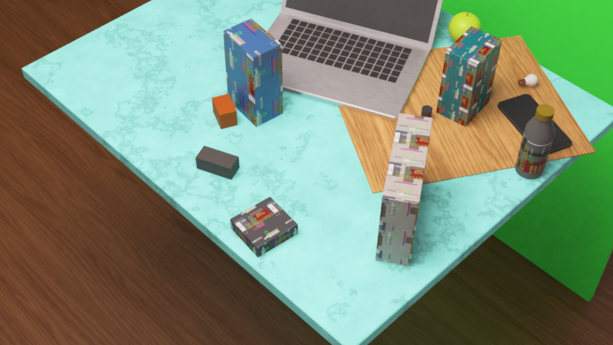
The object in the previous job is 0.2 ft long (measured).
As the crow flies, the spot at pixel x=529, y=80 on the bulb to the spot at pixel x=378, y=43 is 1 ft.
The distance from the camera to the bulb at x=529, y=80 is 5.8 ft.
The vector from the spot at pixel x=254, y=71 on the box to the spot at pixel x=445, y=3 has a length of 2.8 ft.
